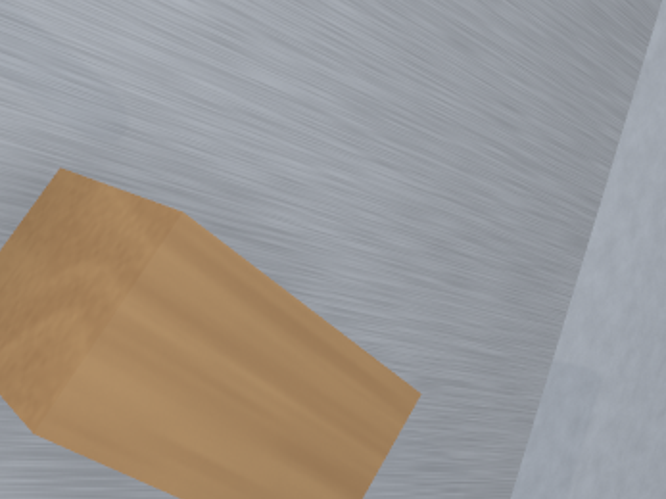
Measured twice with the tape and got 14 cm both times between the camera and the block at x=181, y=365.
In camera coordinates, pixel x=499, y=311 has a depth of 29.2 cm.
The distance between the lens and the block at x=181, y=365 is 14 cm.
